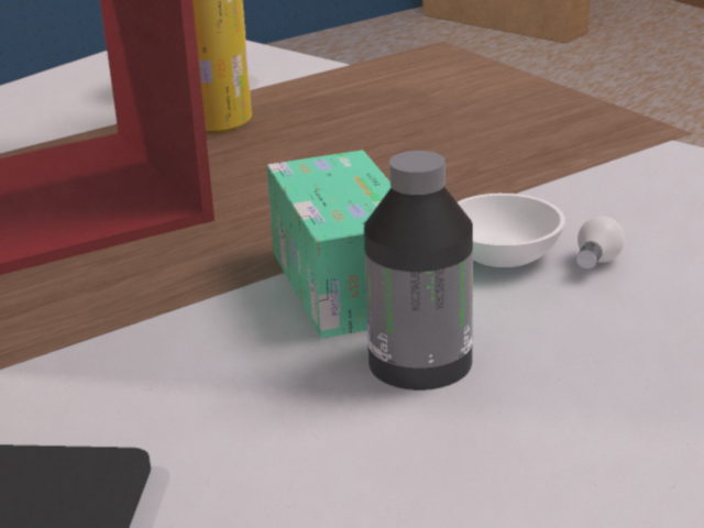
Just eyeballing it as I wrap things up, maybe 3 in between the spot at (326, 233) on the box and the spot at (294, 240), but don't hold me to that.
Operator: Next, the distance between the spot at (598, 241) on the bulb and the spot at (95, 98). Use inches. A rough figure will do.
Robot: roughly 22 in
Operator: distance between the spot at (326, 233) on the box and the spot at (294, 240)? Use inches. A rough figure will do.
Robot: roughly 2 in
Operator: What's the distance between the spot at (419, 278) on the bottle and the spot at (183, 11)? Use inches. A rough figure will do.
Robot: roughly 11 in
